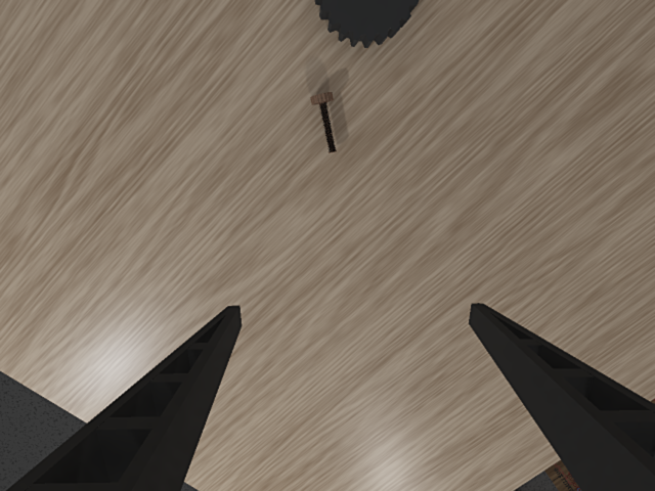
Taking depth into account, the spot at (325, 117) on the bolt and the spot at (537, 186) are 13.8 cm apart.
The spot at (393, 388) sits 25.2 cm from the camera.
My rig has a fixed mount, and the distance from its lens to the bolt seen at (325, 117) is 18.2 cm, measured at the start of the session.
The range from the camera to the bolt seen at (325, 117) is 18.2 cm.
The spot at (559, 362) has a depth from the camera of 7.7 cm.
